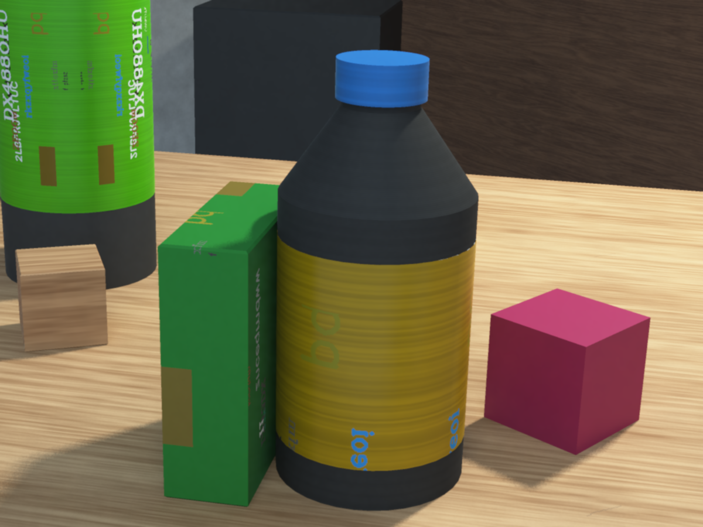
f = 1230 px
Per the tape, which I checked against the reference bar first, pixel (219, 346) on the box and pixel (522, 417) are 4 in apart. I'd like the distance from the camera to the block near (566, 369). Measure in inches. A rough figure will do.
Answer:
about 13 in
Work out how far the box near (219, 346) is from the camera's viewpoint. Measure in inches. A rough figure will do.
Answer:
about 12 in
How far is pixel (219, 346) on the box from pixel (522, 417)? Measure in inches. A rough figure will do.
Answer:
4 in
